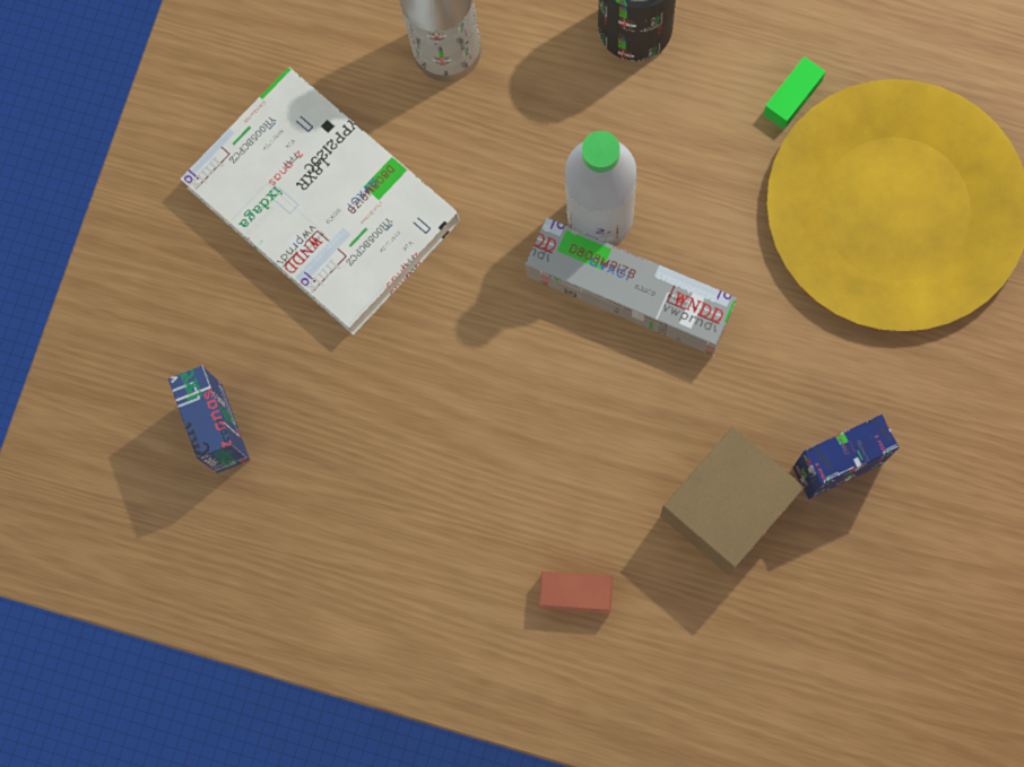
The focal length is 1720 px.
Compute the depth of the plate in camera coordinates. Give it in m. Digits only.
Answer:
1.51
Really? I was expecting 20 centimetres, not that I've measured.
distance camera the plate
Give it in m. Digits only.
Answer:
1.51
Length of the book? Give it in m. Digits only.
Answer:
0.2
